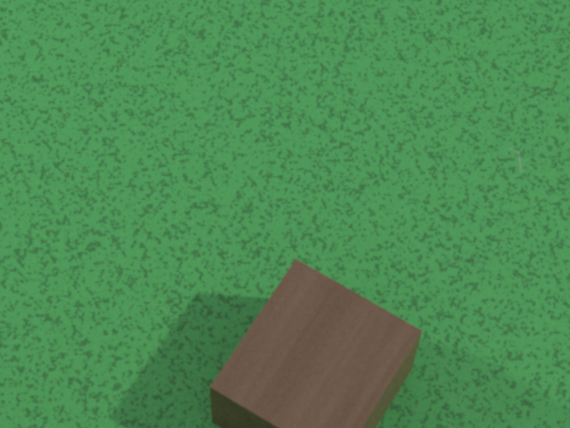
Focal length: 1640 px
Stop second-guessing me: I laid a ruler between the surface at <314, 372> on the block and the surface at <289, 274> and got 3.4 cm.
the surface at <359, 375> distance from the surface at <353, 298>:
2.6 cm
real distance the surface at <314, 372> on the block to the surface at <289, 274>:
3.4 cm
